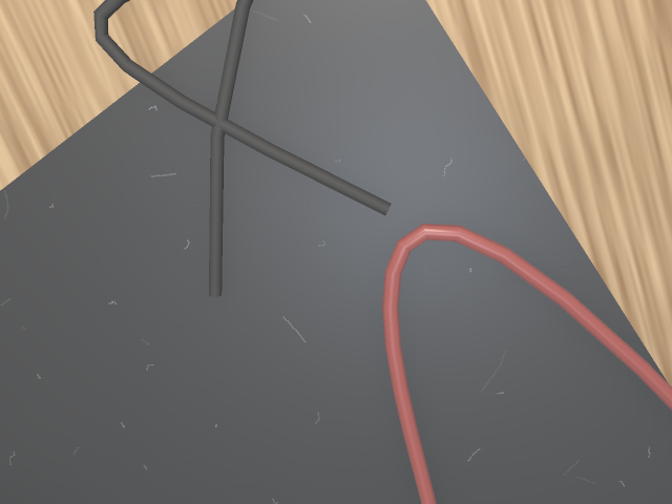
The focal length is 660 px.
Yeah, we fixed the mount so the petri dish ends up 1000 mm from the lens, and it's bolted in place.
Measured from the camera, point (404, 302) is 228 mm away.
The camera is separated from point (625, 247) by 216 mm.
